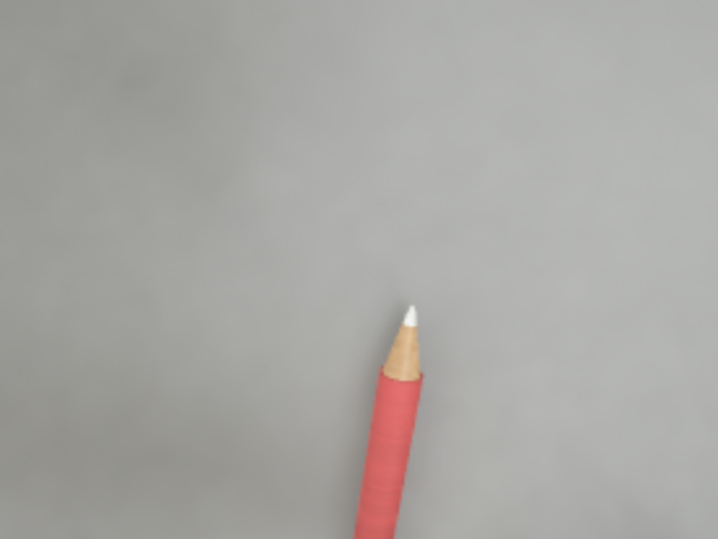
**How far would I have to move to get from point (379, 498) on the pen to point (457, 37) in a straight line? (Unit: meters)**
0.108

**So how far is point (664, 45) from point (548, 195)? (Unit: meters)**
0.038

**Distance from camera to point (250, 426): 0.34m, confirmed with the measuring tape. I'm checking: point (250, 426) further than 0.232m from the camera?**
Yes

